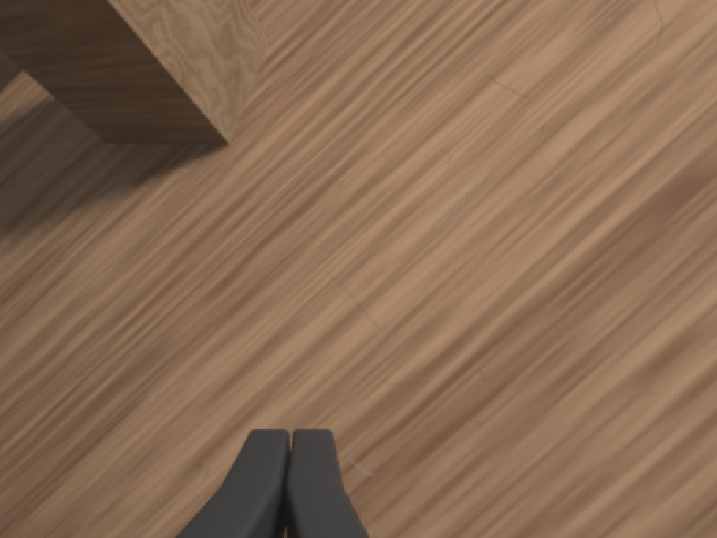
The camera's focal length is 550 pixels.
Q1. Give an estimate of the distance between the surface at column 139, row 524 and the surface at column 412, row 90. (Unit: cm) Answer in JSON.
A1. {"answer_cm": 16.6}

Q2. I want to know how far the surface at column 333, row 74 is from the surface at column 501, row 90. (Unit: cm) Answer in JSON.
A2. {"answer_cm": 6.4}

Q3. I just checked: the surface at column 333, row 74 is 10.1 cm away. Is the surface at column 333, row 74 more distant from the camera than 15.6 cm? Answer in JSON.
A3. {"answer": false}

